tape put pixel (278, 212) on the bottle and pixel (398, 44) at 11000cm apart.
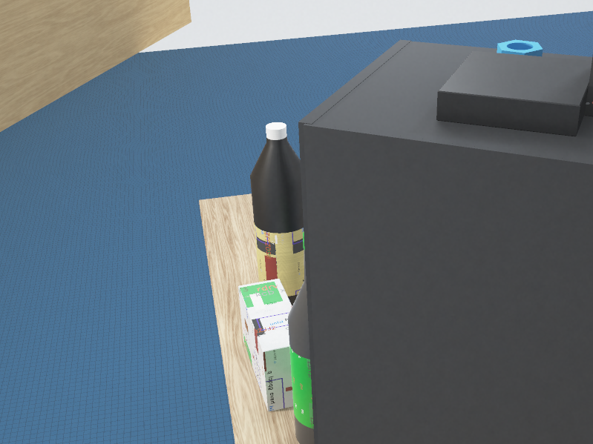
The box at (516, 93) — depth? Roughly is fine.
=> 63cm.
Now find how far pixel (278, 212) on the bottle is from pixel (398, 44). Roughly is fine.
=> I think there's been a mix-up: it looks like 40cm, not 11000cm.
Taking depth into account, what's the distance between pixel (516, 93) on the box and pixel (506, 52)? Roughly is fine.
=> 13cm.
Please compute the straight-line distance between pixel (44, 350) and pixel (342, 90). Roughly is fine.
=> 218cm.
